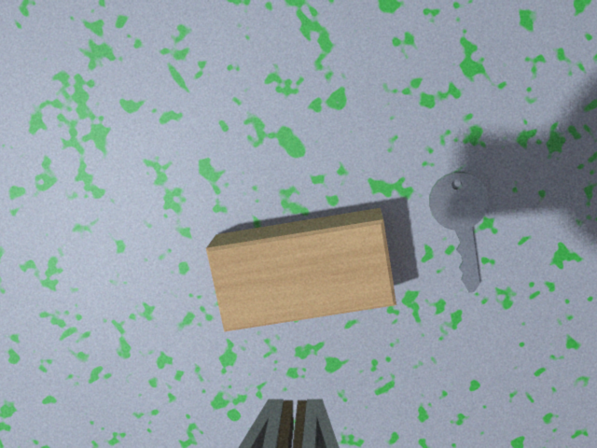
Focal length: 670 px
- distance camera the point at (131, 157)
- 26.6 cm
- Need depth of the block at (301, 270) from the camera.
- 24.8 cm
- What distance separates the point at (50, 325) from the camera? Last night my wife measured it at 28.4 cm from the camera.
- 28.4 cm
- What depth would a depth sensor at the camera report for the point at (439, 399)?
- 28.1 cm
